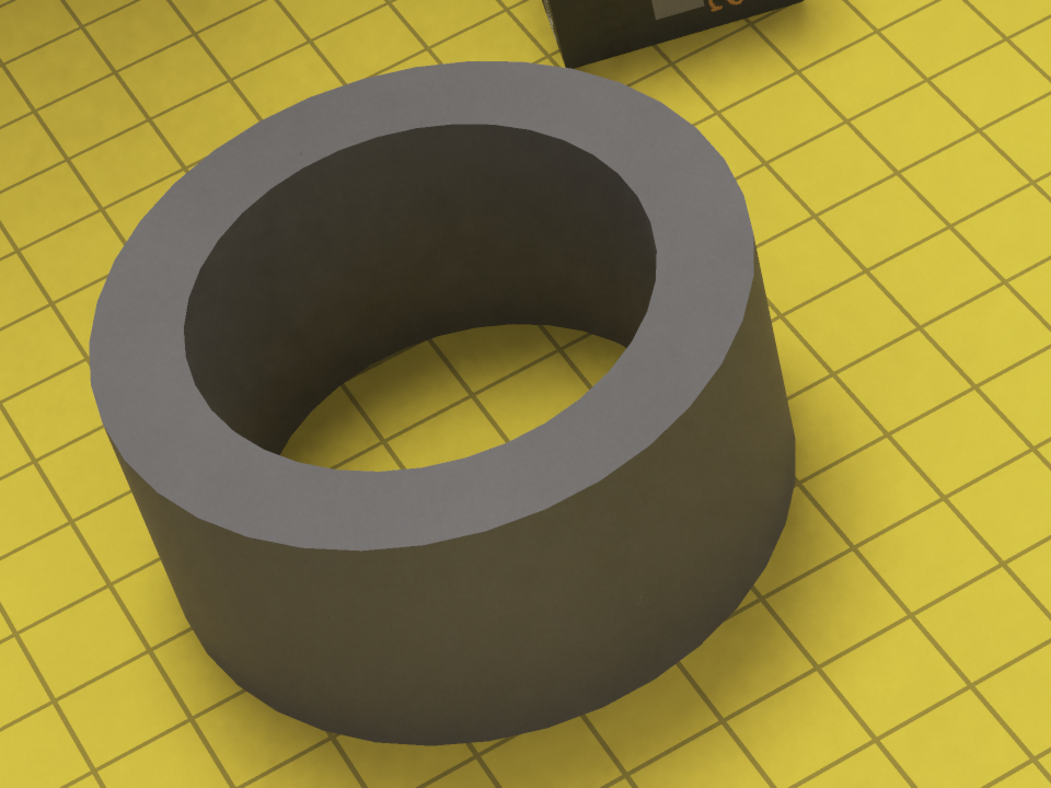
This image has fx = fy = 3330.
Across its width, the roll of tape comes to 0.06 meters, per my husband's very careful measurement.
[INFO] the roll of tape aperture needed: 0.06 meters
